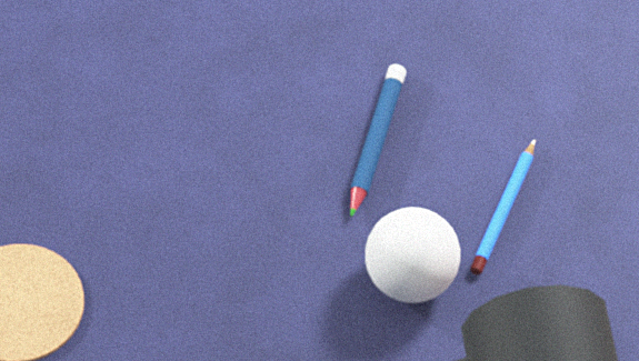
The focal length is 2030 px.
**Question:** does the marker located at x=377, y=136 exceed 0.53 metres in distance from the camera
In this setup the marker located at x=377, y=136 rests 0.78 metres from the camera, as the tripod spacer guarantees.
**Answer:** Yes.

